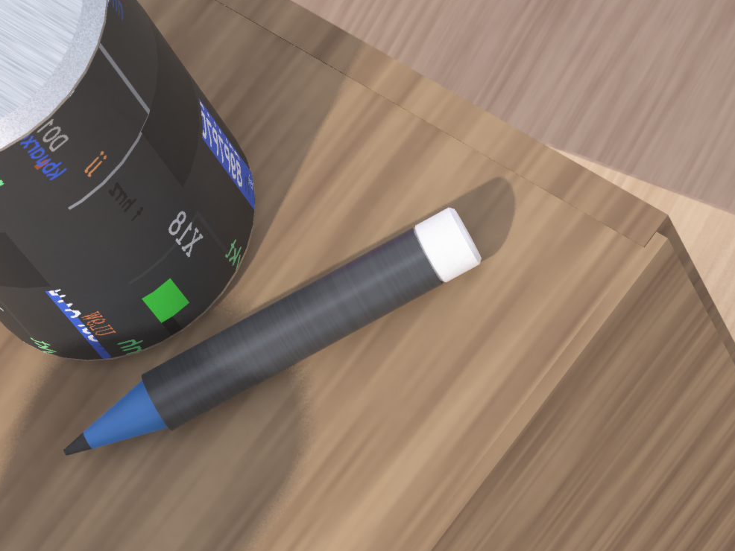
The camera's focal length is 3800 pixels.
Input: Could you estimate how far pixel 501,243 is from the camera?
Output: 91.8 cm
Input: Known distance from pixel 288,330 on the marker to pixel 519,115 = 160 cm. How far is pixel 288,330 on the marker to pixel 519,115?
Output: 160 cm
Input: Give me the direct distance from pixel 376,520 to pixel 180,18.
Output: 16.2 cm
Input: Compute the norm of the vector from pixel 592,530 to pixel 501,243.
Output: 8.3 cm
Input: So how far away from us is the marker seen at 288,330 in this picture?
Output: 93.7 cm
